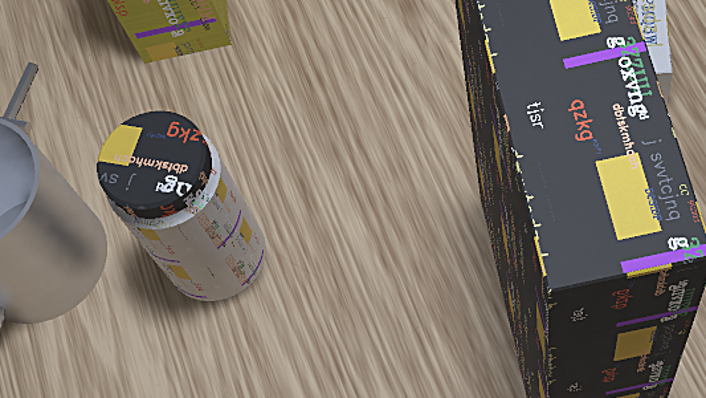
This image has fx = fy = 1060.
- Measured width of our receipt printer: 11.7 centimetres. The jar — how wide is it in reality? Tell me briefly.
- 6.3 centimetres or so.
